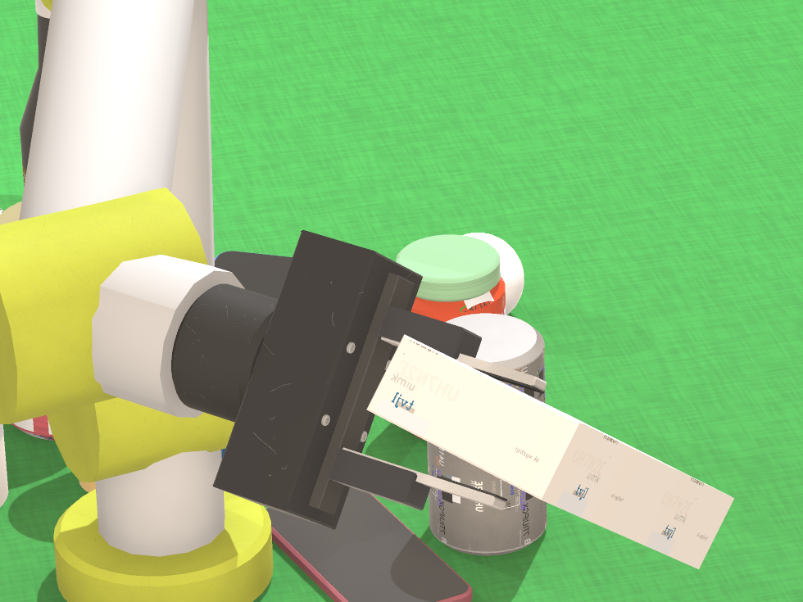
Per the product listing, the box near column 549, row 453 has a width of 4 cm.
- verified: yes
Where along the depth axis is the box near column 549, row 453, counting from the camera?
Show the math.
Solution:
True size = 4.0 cm (as stated)
Opposite edges: (530, 494), (569, 415)
Size in pixels = √((569 - 530)² + (494 - 415)²) = 88 px
Focal length ≈ 4260 px
Distance from the camera = focal length × true size / size in pixels = 4260 × 4.0 / 88 = 193.6 cm
